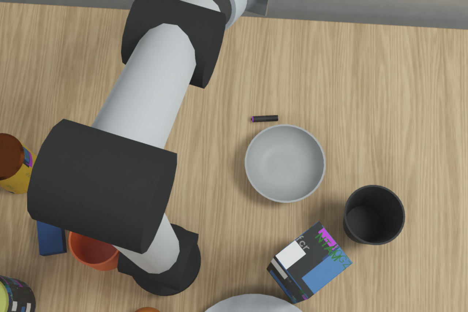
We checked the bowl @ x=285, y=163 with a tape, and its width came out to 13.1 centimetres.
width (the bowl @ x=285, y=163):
13.1 centimetres.
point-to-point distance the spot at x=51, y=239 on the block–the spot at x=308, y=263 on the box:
42.9 centimetres.
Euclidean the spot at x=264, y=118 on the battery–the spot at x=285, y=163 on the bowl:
8.4 centimetres.
